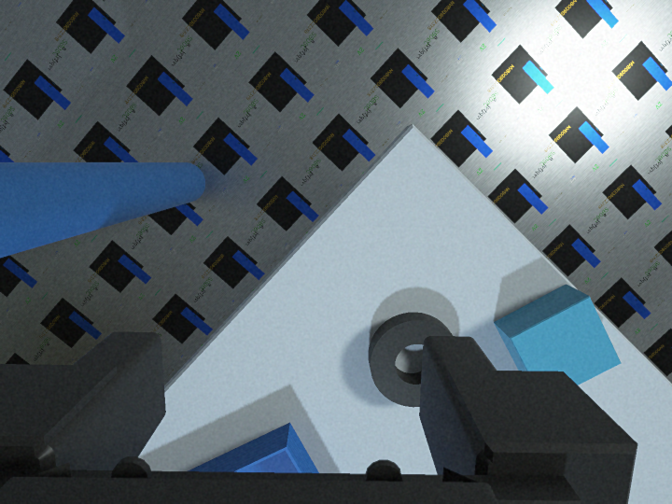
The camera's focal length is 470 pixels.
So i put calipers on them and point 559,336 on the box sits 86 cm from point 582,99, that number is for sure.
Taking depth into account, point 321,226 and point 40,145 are 92.3 cm apart.
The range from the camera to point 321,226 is 33.1 cm.
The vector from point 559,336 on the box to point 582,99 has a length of 86 cm.
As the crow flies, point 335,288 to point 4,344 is 106.8 cm.
